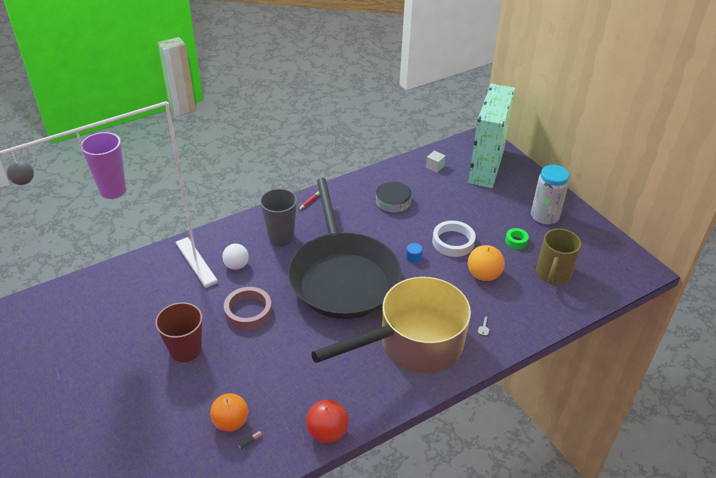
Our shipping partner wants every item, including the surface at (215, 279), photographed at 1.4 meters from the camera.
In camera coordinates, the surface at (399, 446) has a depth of 2.33 meters.
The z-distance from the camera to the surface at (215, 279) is 1.59 meters.
